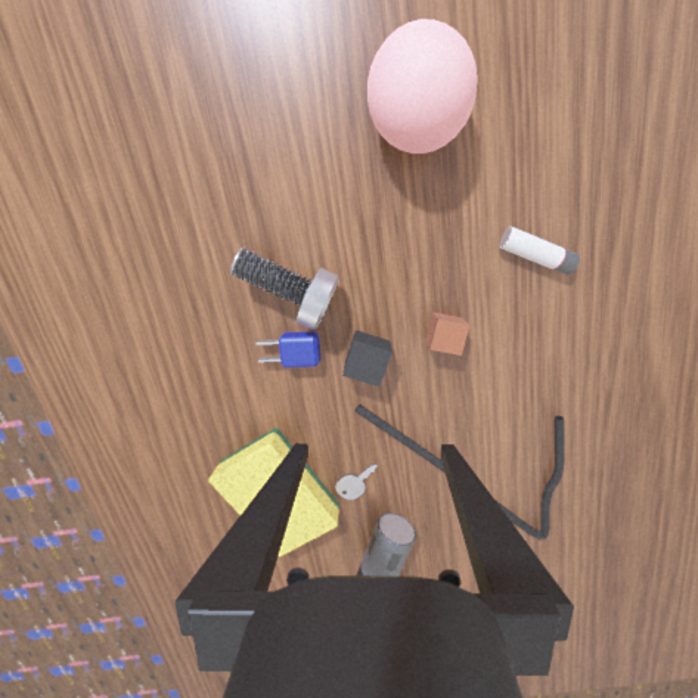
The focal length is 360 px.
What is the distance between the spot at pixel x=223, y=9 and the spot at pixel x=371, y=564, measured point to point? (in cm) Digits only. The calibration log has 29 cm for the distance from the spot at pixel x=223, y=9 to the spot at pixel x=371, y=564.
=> 29
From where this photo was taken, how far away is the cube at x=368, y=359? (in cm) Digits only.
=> 18
